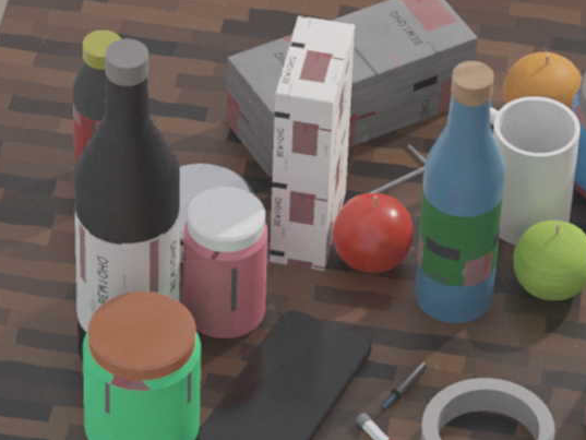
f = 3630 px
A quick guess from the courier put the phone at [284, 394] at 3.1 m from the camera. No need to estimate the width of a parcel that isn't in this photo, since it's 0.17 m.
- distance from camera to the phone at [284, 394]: 2.71 m.
